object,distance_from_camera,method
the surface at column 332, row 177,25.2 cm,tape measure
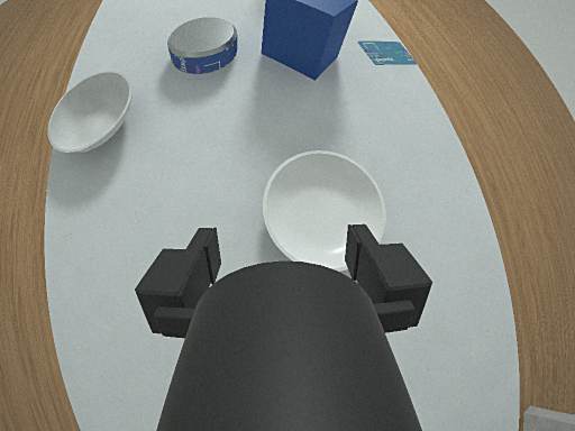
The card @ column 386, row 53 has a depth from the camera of 33.4 cm.
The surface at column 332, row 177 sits 25.2 cm from the camera.
